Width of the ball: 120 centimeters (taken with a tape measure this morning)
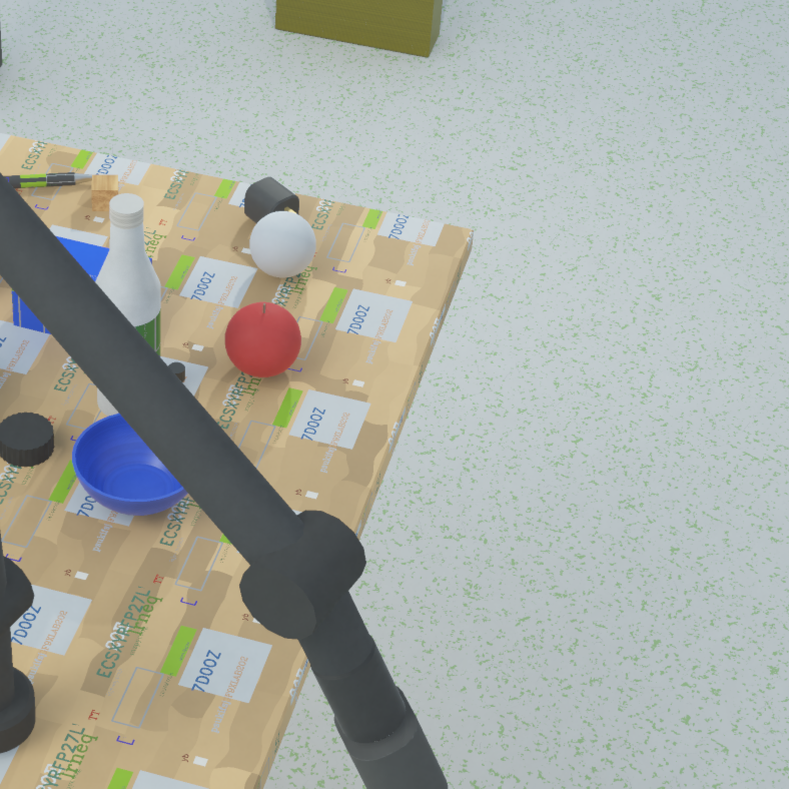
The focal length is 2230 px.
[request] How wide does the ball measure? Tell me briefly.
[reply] Roughly 6 centimeters. The 120 centimeters figure must have the wrong number or unit.
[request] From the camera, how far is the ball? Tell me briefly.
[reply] Maybe 220 centimeters.
